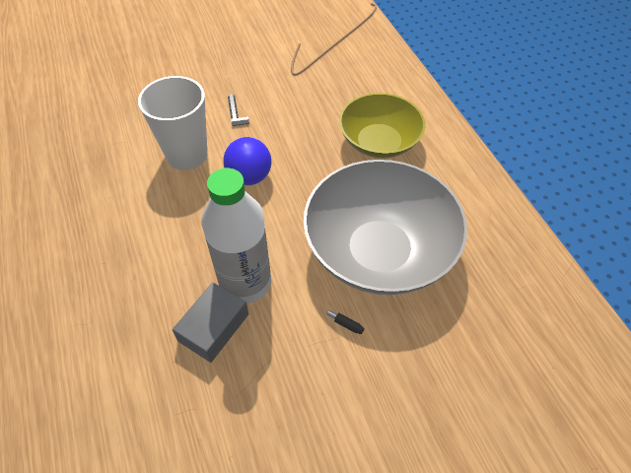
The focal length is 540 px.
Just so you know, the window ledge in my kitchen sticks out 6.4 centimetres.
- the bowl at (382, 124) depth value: 71.3 centimetres
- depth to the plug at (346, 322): 54.4 centimetres
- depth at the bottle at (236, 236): 47.2 centimetres
